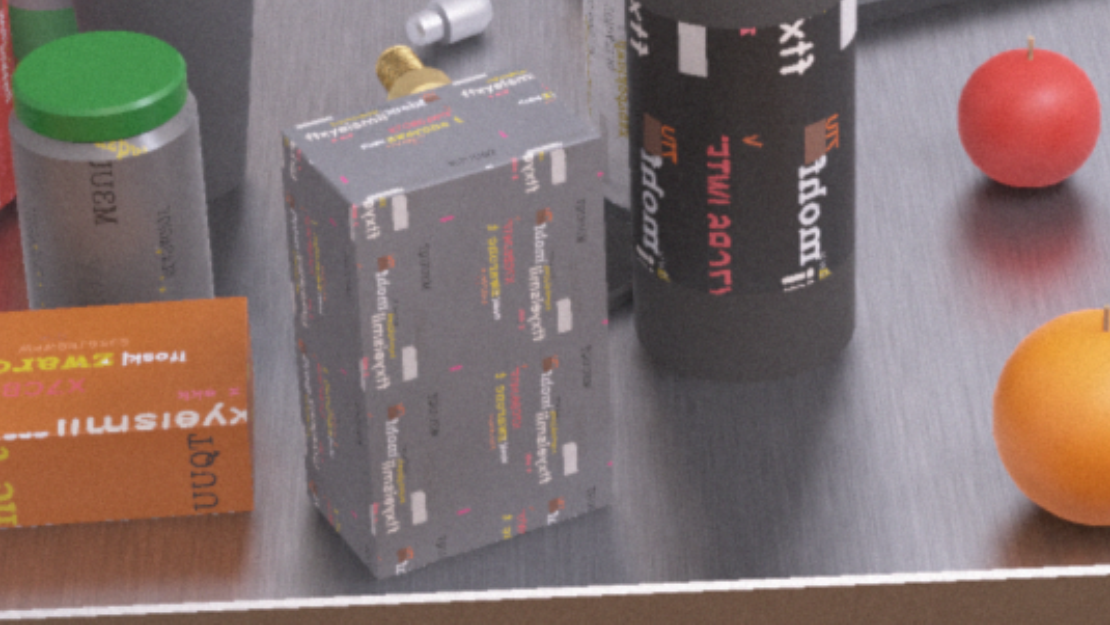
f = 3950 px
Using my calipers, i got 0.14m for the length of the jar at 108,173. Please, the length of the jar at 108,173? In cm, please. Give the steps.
True size ≈ 14.0 cm (from the question)
There's nothing to calculate: the length is 14.0 cm.
